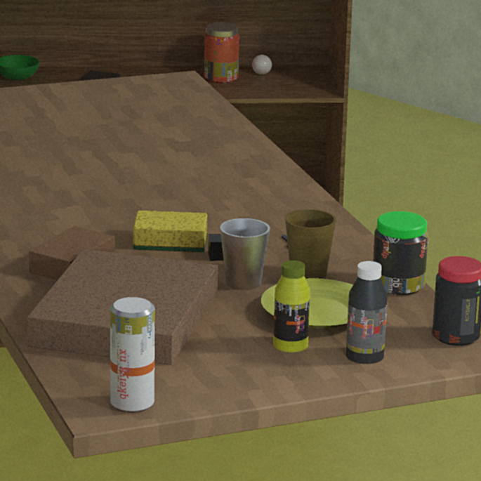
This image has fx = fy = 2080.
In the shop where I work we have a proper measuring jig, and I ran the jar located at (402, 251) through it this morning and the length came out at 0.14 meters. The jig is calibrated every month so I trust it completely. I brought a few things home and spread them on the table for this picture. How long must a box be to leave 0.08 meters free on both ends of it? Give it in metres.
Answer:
0.3 meters.
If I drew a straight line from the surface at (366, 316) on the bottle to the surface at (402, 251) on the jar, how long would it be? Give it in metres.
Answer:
Approx. 0.27 meters.
